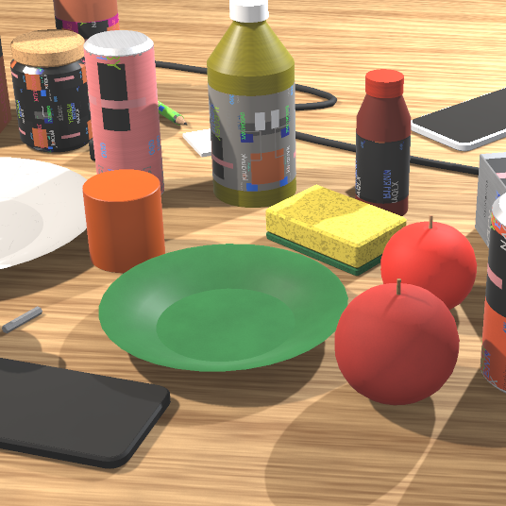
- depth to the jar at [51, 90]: 1011 millimeters.
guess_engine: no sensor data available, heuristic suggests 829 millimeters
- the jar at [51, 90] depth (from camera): 1011 millimeters.
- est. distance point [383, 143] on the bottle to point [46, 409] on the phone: 343 millimeters.
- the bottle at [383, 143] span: 111 millimeters.
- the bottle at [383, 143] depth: 918 millimeters.
